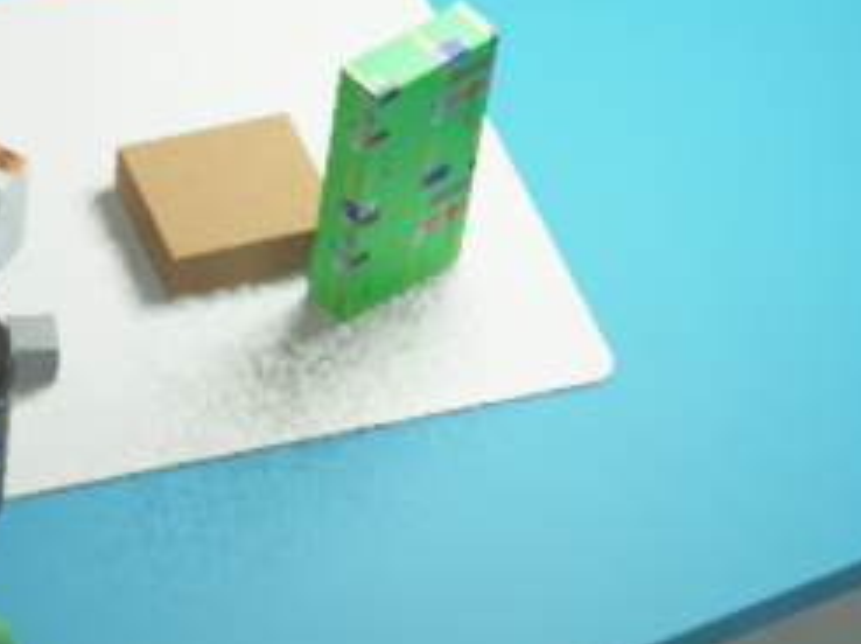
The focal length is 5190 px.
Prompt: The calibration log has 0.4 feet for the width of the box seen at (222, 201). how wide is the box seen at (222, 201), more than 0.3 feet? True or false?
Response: true

